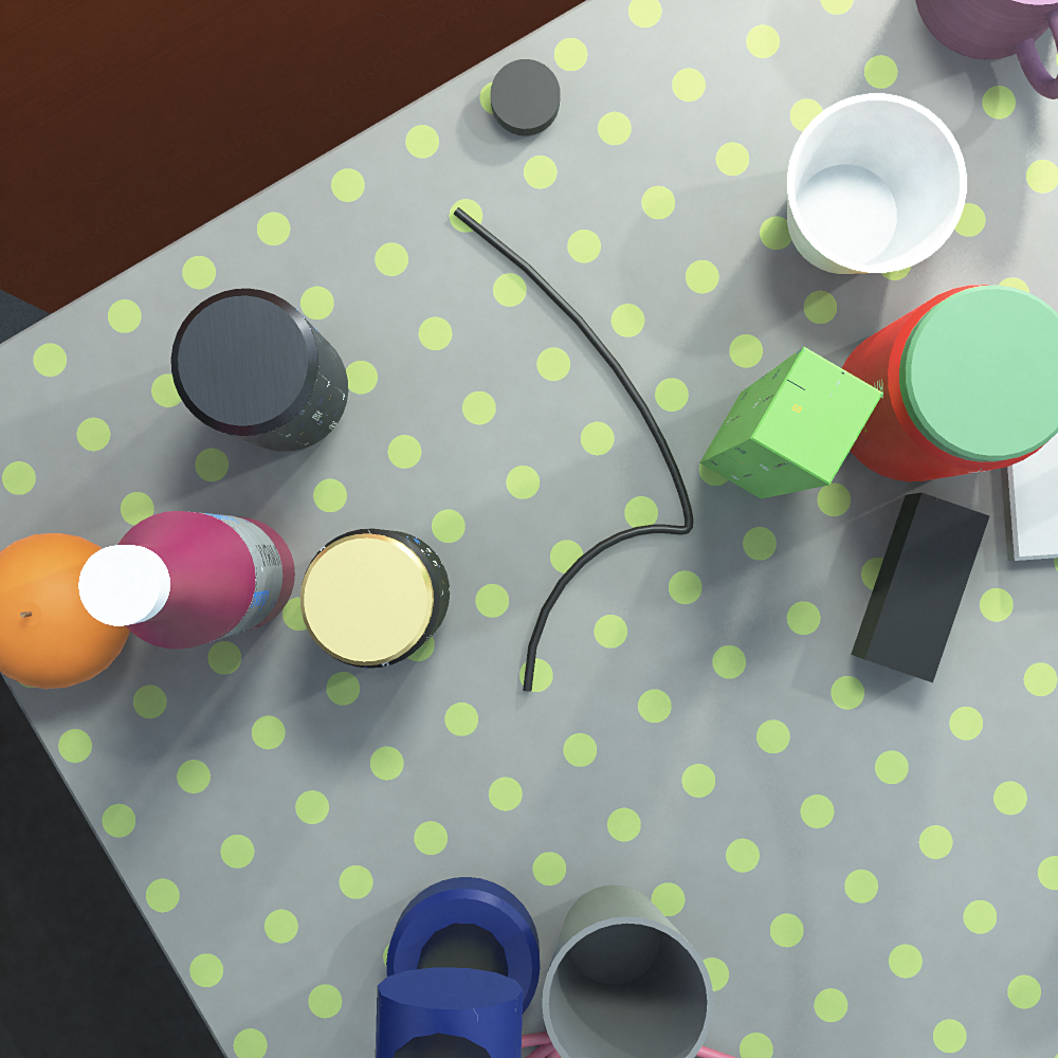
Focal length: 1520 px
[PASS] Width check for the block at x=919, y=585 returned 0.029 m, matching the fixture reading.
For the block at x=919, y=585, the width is 0.029 m.
